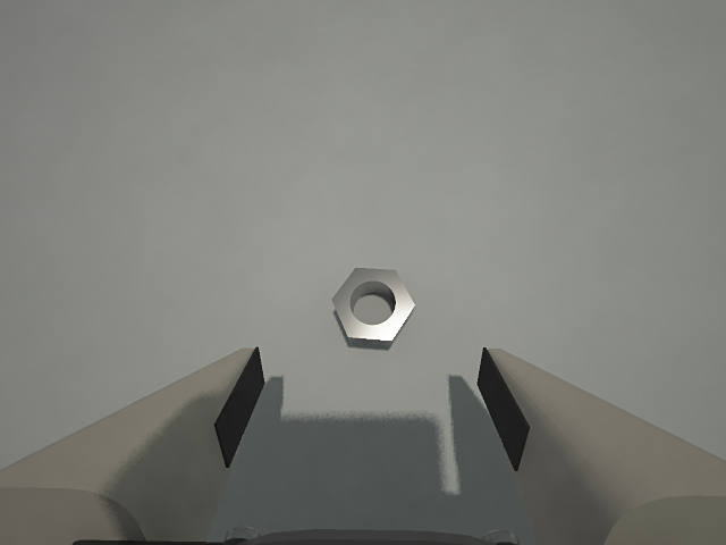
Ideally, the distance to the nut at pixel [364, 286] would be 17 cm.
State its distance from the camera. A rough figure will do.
15 cm
